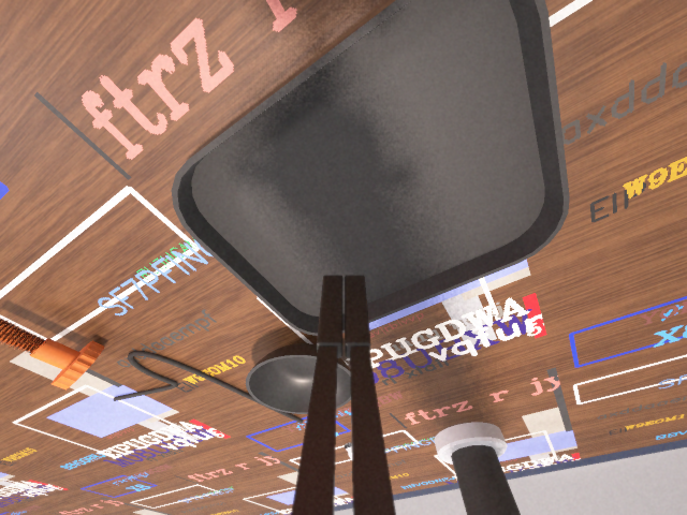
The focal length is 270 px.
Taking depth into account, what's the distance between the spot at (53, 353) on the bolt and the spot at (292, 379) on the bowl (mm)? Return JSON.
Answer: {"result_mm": 195}
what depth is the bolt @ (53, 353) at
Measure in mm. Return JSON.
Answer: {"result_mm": 218}
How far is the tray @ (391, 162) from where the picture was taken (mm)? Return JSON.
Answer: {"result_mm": 153}
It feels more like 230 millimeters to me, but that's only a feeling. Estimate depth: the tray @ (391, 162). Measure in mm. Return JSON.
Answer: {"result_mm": 153}
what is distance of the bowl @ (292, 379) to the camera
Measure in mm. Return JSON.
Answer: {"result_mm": 275}
